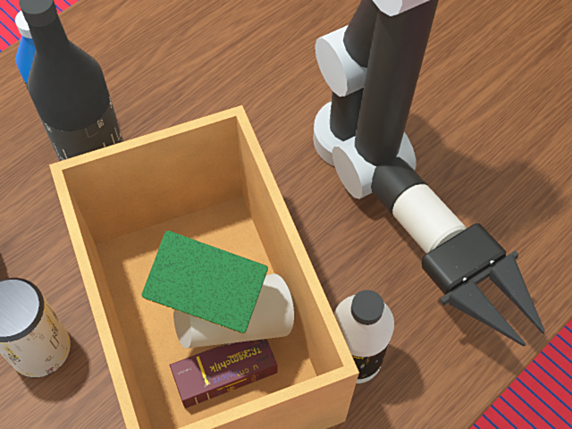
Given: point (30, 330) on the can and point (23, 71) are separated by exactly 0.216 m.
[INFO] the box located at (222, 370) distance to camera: 0.637 m
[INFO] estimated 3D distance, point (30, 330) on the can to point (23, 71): 0.216 m
